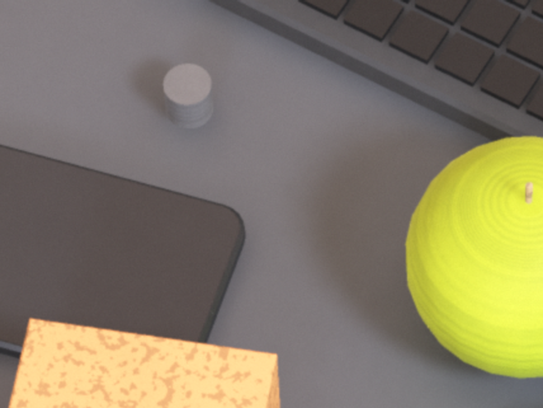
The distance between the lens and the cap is 1.67 metres.
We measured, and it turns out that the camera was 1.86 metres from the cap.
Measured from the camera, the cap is 1.86 metres away.
